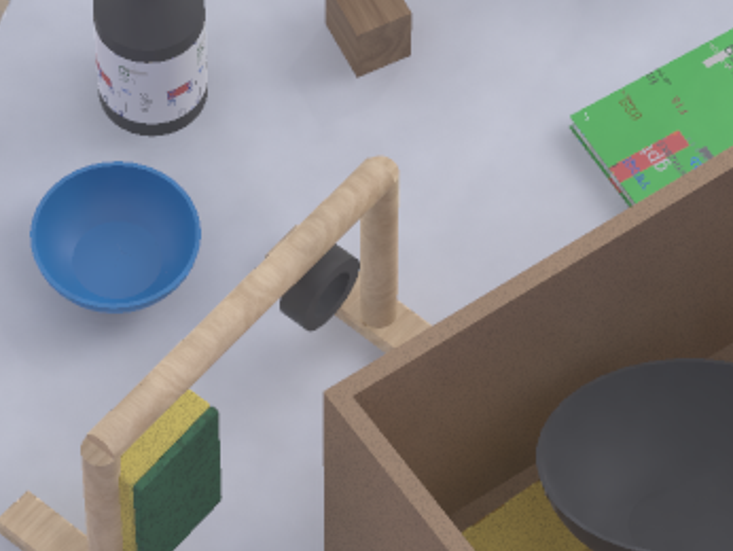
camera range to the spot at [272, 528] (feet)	12.5
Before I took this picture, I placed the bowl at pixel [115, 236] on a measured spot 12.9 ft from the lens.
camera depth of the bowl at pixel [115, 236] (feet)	12.9
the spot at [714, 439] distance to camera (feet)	12.4
